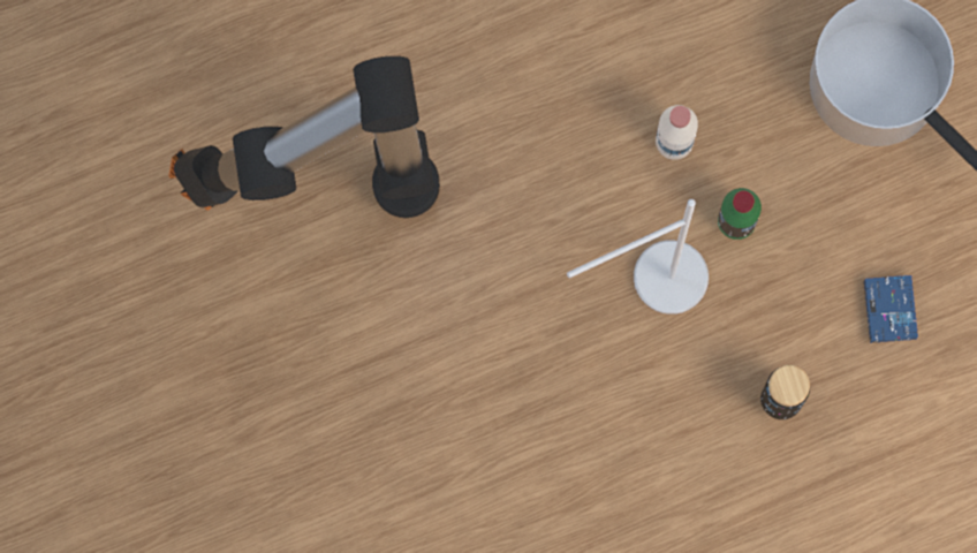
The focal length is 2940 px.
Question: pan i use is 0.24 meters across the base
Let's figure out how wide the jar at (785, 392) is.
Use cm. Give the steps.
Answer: Distance ≈ 413.9 cm
Edge pixels: (766, 383), (803, 401)
Apparent span = √((803 − 766)² + (401 − 383)²) = 41 px
Actual span = distance × apparent span / focal length = 413.9 × 41 / 2940 = 5.8 cm
